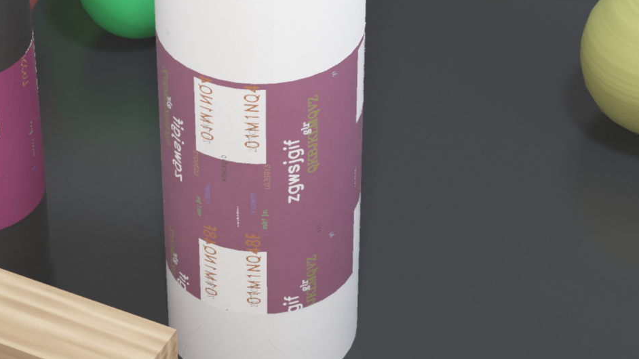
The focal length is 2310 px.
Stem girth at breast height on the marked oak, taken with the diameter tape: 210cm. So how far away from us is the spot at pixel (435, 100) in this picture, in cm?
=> about 104.8 centimeters
